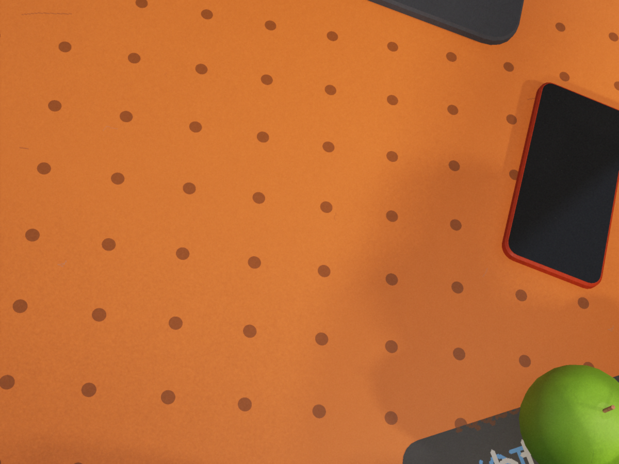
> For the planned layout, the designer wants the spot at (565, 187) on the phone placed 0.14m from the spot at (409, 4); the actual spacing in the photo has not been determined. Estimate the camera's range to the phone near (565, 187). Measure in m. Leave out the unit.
0.692
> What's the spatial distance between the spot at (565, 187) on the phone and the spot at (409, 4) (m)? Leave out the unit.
0.184
